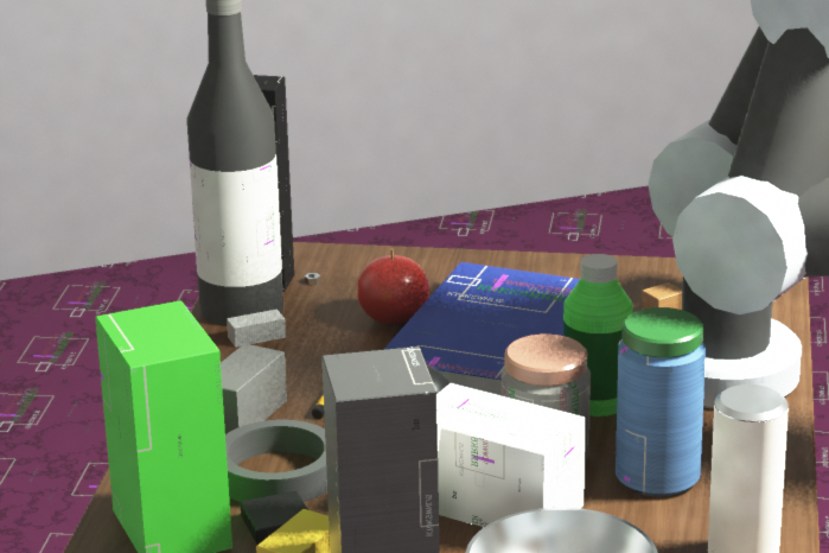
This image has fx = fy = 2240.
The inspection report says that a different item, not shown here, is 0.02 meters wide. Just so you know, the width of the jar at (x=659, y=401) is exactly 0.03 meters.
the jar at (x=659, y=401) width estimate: 0.03 meters.
